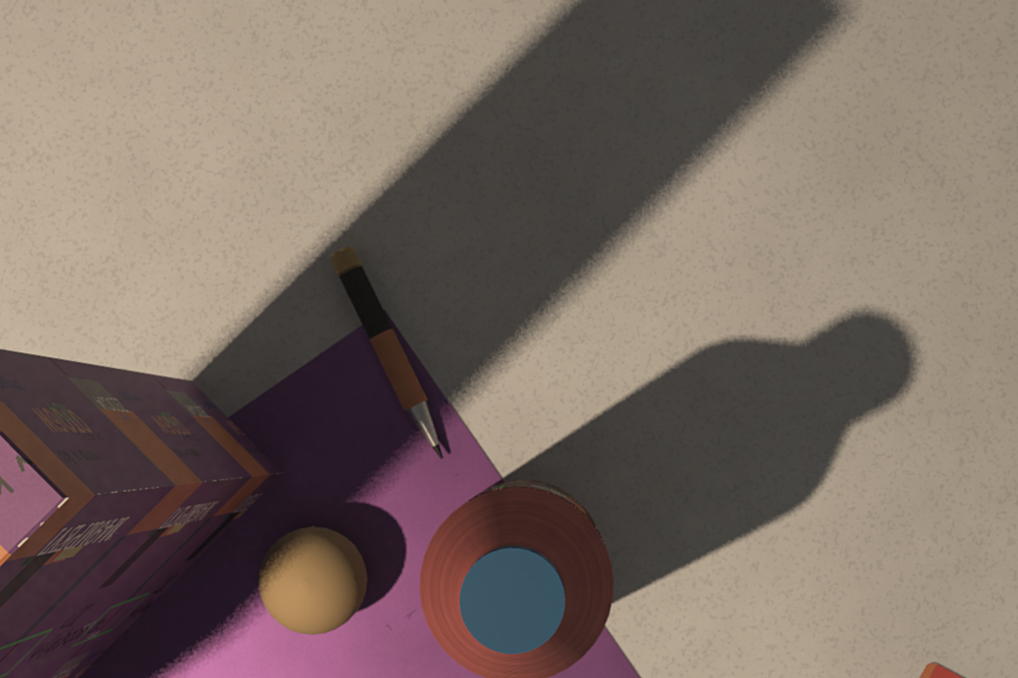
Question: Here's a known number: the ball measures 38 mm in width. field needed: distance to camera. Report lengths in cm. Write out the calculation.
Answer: Real span = 3.8 cm (given)
Opposite edges: (275, 618), (350, 542)
Span in the image = sqrt((350 - 275)^2 + (618 - 542)^2) = 107 px
Focal length: about 1740 px
Distance from the camera = focal length * real span / span in the image = 1740 * 3.8 / 107 = 61.8 cm
